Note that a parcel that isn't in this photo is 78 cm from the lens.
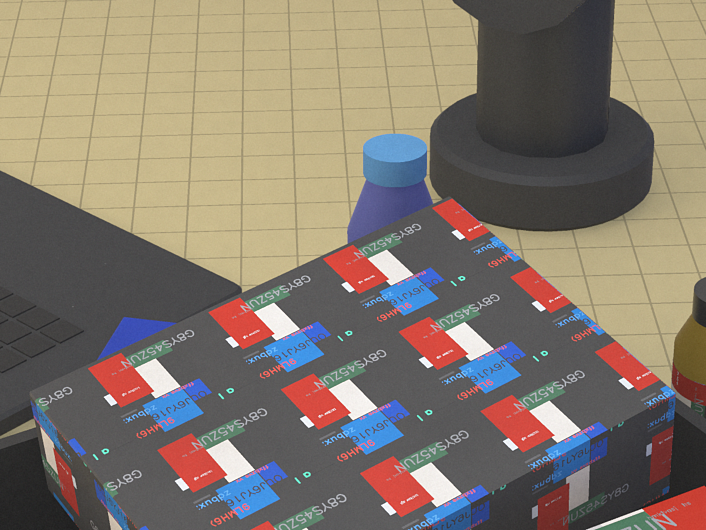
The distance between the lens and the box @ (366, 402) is 87.5 cm.
